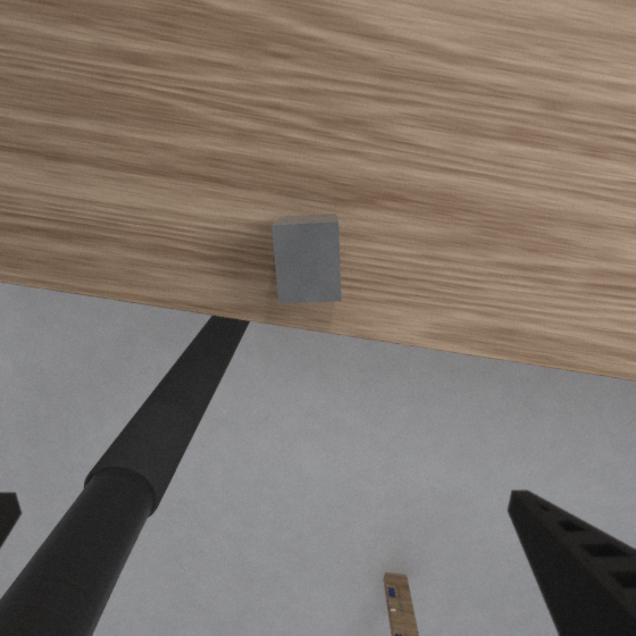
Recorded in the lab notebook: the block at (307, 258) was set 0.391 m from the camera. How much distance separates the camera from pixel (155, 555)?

around 2.017 m

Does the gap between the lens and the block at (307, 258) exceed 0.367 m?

yes

